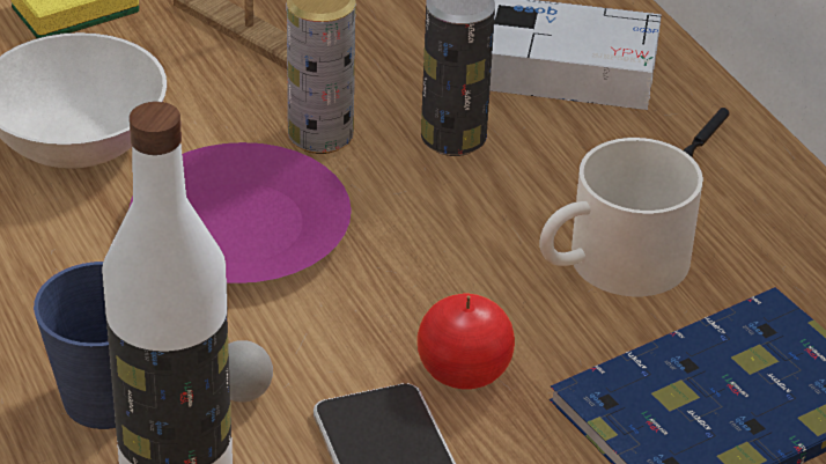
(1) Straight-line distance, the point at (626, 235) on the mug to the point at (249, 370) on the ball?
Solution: ~0.3 metres.
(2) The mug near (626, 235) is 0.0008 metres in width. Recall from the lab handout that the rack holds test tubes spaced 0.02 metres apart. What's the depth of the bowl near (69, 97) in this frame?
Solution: ~1.75 metres.
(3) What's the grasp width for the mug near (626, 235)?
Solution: 0.0008 metres can't be right. It looks like about 0.1 metres.
